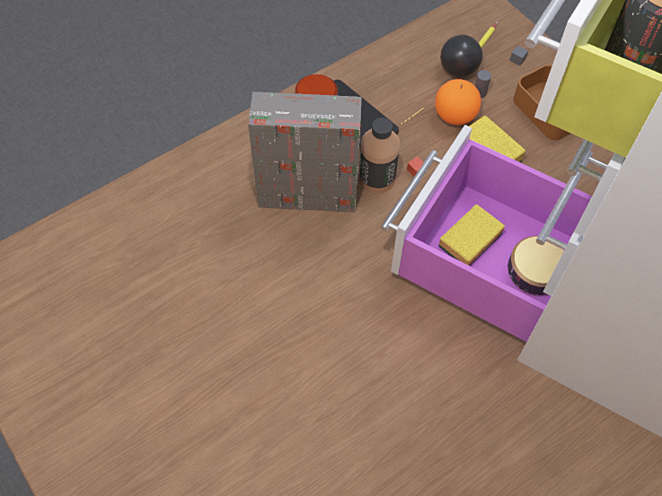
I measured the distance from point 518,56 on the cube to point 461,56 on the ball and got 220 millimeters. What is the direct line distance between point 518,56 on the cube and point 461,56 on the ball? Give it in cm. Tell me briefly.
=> From point 518,56 on the cube to point 461,56 on the ball it is 22cm.
